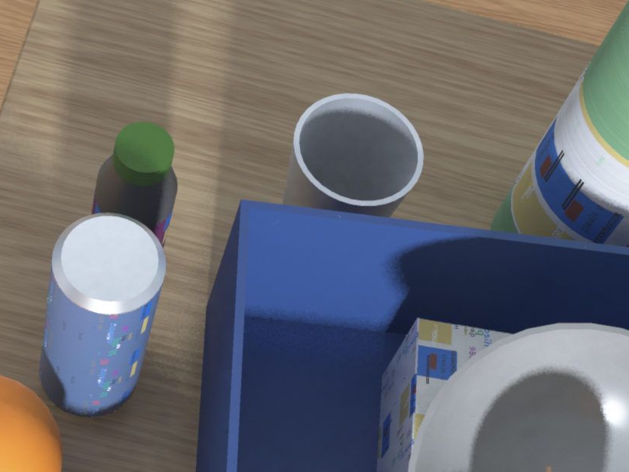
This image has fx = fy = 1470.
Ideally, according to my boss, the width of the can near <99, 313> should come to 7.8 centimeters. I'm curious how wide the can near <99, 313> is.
It measures about 5.2 centimeters.
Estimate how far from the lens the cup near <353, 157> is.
Somewhere near 82.5 centimeters.
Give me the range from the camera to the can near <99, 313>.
It's roughly 66.7 centimeters from the lens.
